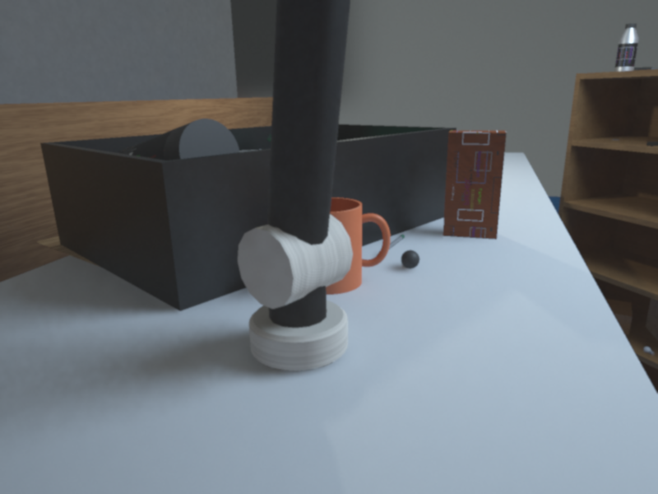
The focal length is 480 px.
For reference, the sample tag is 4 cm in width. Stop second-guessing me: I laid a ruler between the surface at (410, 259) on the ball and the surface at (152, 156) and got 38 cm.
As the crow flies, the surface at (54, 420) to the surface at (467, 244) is 62.6 cm.
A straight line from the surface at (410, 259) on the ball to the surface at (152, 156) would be 38 cm long.
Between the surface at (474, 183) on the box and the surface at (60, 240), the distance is 71.8 cm.
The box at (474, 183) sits 80.4 cm from the camera.
